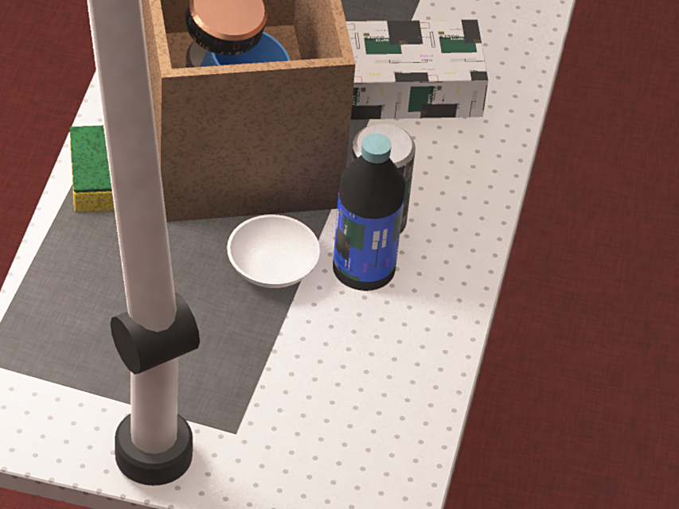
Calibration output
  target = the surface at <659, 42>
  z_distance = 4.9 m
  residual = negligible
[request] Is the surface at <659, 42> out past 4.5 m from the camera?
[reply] yep
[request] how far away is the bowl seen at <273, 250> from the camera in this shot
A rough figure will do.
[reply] 3.3 m
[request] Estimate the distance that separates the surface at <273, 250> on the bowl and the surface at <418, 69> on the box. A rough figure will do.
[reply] 0.3 m
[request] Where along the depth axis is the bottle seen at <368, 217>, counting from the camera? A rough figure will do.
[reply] 3.2 m
